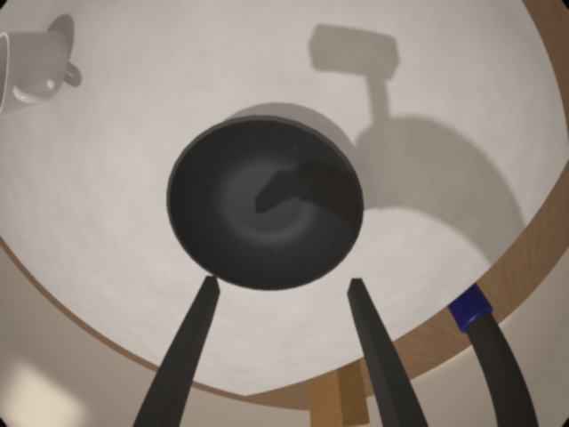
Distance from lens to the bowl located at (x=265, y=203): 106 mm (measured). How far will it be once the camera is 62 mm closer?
That would be 44 mm.
